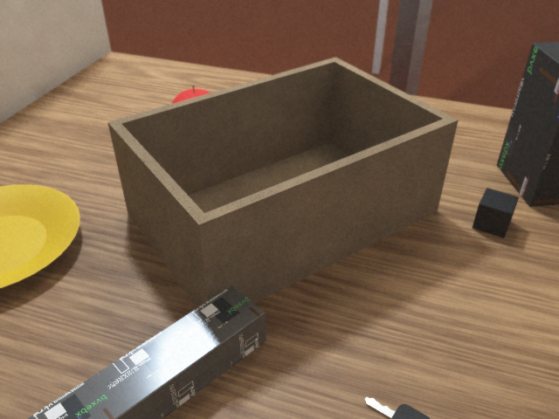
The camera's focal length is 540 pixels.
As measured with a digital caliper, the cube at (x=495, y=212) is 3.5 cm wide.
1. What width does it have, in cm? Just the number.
3.5
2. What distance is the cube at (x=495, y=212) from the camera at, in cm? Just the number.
57.8
